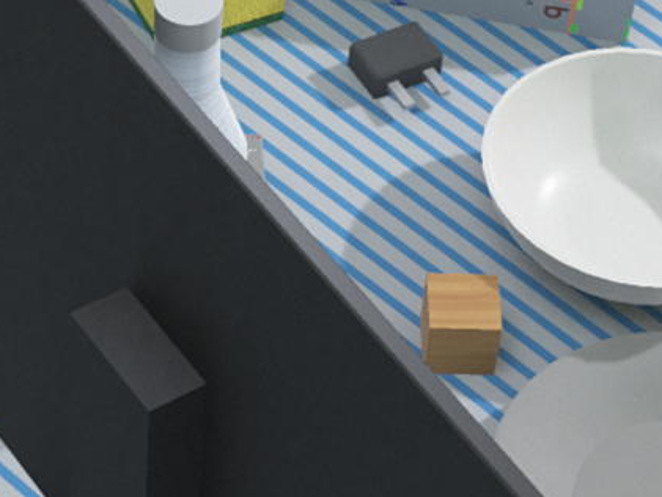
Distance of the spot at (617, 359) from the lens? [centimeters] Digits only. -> 143.3
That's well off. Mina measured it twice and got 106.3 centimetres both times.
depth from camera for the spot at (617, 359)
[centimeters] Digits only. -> 106.3
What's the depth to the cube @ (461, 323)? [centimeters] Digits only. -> 105.3
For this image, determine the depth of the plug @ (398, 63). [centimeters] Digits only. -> 115.6
